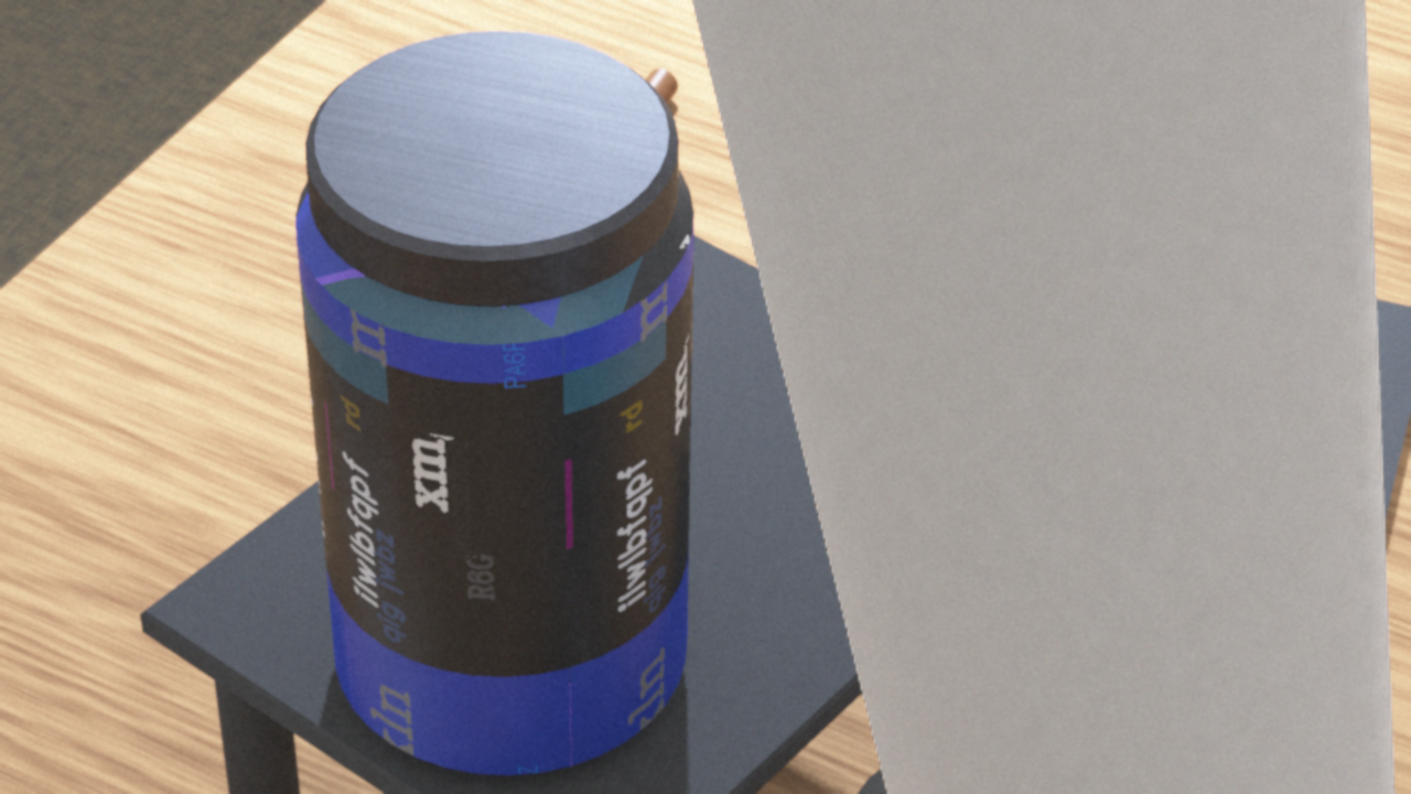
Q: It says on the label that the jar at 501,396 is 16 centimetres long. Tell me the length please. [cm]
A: 16 centimetres.
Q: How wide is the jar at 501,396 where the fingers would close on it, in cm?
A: 7.7 centimetres
